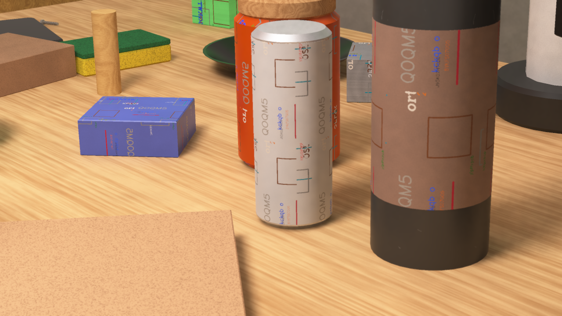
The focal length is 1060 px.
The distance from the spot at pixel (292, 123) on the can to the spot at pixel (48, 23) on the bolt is 75 centimetres.
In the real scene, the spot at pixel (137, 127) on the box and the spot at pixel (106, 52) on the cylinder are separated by 19 centimetres, point to point.
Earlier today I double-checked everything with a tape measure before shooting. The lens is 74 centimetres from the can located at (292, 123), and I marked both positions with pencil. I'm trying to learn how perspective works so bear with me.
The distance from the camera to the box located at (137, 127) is 92 centimetres.
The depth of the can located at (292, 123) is 74 centimetres.
